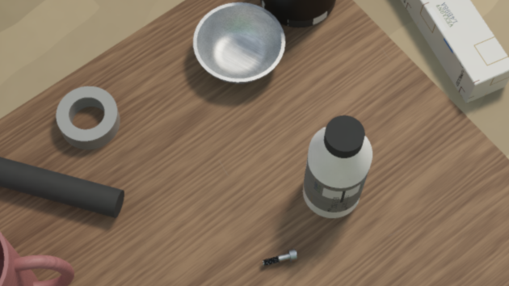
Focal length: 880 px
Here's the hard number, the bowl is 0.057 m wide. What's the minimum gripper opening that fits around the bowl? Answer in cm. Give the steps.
Real span ≈ 5.7 cm (given)
No estimate is needed, so the answer is 5.7 cm.
